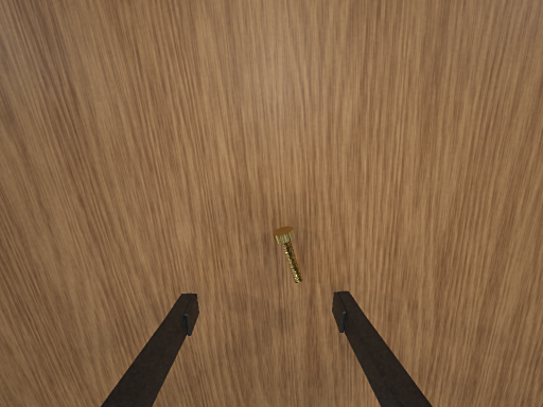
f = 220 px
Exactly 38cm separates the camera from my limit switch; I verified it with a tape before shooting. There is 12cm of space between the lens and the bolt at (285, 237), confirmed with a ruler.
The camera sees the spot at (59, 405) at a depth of 17cm.
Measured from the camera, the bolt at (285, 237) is 12cm away.
